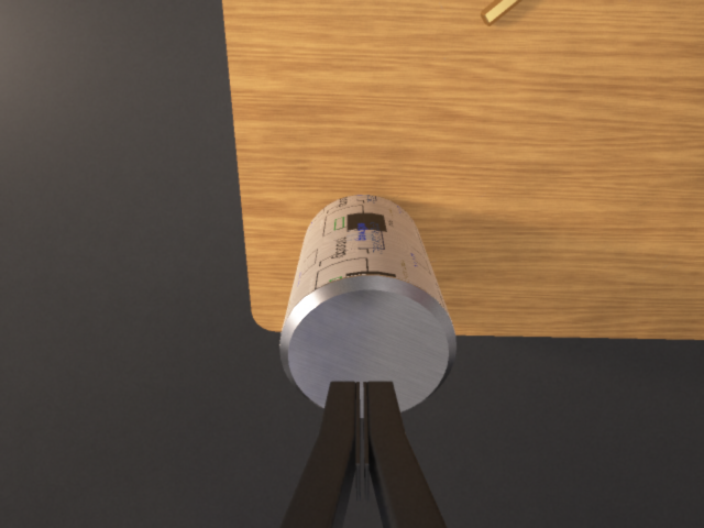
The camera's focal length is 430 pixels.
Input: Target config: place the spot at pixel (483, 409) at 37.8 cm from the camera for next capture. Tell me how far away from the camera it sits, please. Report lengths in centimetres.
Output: 33.8
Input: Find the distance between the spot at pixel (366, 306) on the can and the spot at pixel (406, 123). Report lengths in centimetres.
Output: 12.4
